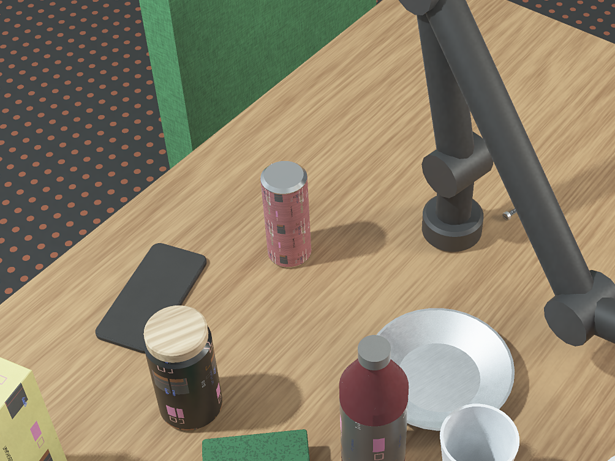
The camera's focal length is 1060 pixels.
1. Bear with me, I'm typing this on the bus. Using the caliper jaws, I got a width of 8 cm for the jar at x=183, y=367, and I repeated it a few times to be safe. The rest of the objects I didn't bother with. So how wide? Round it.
The width across the jar at x=183, y=367 works out to 8 cm.
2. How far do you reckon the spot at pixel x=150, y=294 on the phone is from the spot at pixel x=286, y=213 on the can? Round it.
The vector from the spot at pixel x=150, y=294 on the phone to the spot at pixel x=286, y=213 on the can has a length of 23 cm.
